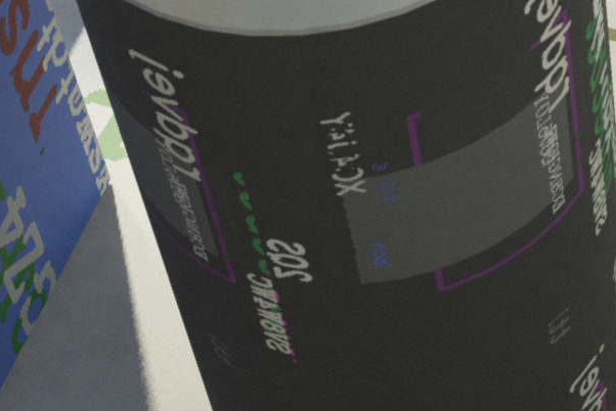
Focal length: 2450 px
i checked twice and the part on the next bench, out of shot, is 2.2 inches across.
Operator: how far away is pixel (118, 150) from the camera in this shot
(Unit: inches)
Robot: 16.5 inches
